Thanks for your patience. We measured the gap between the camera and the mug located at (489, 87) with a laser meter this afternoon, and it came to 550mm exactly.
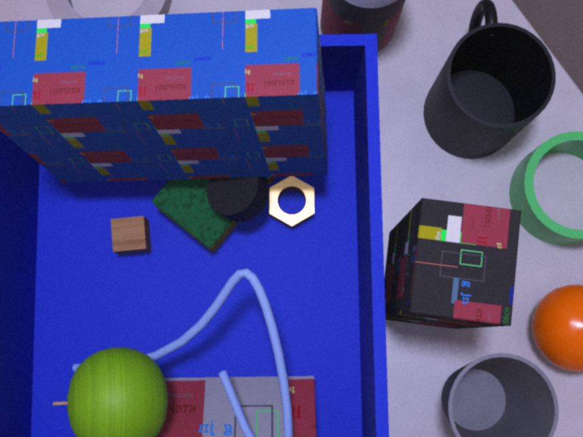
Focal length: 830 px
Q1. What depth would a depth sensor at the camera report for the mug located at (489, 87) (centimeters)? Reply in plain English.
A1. Measured from the camera, the mug located at (489, 87) is 55 centimeters away.

